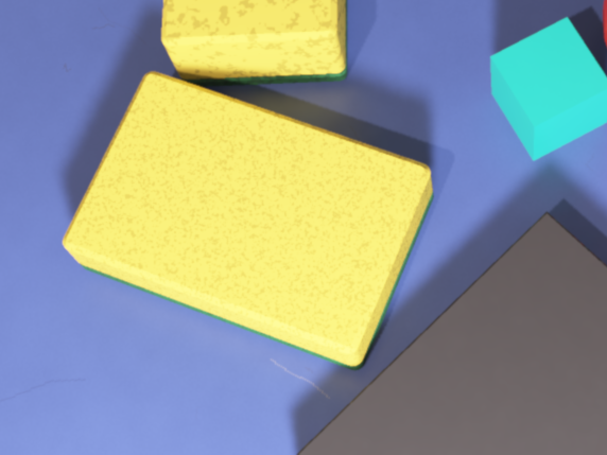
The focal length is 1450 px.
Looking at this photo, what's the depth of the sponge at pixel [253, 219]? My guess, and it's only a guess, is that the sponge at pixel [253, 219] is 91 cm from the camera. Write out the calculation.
True span: about 11.2 cm
Endpoints: (102, 159), (402, 272)
Apparent span = sqrt((402 - 102)^2 + (272 - 159)^2) = 321 px
Depth = focal length * true span / apparent span = 1450 * 11.2 / 321 = 50.6 cm
